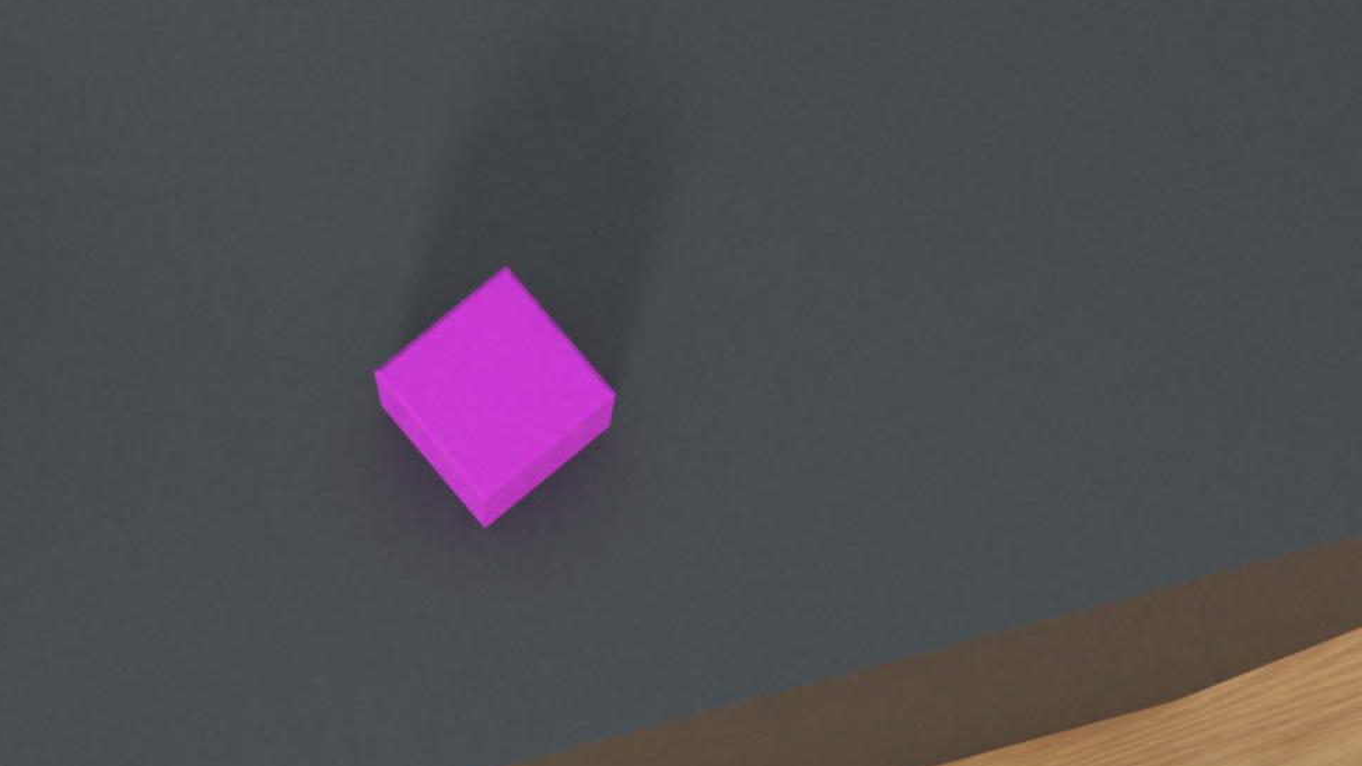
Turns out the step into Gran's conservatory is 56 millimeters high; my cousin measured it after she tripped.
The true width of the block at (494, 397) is 24 millimeters.
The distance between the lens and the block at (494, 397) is 342 millimeters.
